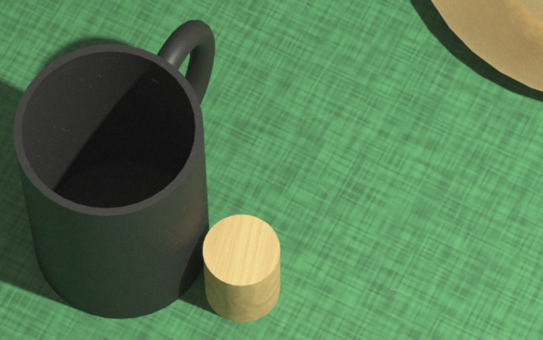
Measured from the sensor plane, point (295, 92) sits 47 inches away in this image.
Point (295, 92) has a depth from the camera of 47 inches.
